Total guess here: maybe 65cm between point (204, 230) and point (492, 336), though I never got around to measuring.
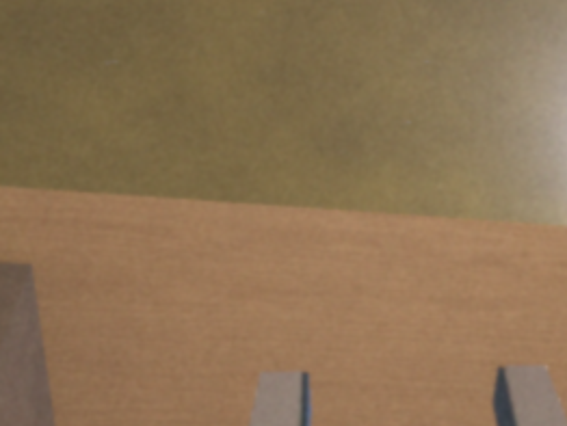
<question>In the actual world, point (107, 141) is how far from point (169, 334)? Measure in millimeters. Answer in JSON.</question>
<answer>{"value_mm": 1258}</answer>
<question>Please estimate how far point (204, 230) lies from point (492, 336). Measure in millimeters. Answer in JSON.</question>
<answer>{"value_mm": 669}</answer>
